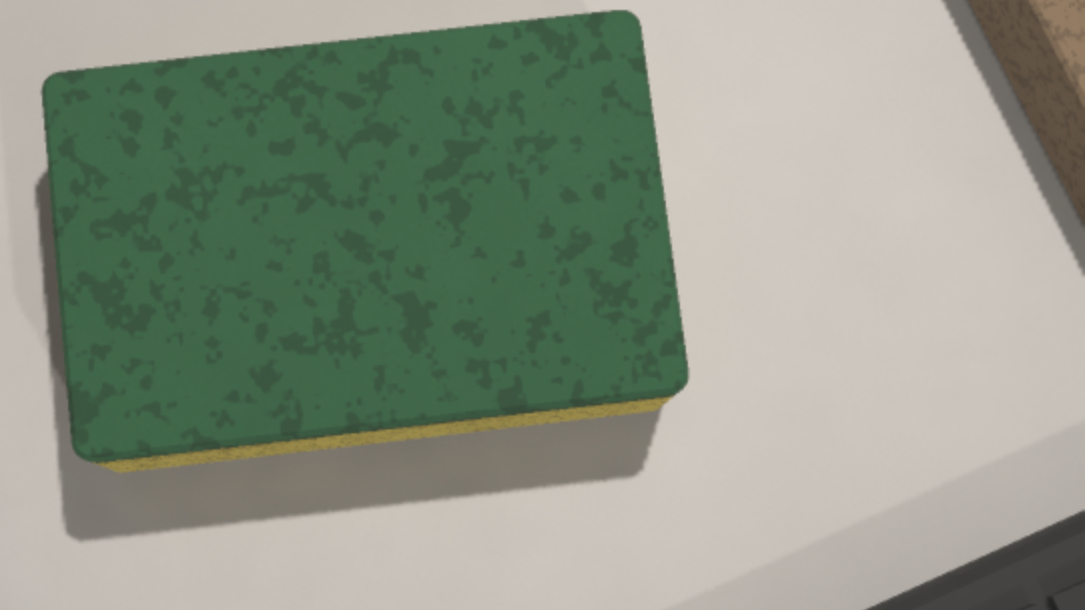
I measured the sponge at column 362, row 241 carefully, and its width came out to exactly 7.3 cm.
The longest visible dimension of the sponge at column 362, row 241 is 10.9 cm.
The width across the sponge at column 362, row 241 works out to 7.3 cm.
